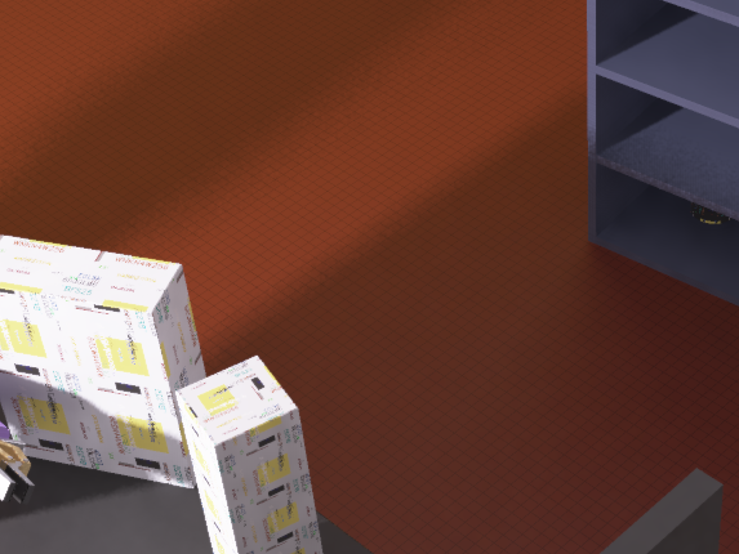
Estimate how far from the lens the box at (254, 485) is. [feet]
Approx. 4.3 feet.
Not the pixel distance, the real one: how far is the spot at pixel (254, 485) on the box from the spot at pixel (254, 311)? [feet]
Approx. 5.4 feet.
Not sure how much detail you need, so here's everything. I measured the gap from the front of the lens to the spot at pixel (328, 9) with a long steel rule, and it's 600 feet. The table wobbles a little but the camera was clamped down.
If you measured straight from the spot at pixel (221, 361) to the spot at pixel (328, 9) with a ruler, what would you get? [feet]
Approx. 3.3 feet.
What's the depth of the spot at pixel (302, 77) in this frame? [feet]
Approx. 11.3 feet.
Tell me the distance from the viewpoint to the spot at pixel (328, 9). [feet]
I think there's been a mix-up: it looks like 11.9 feet, not 600 feet.
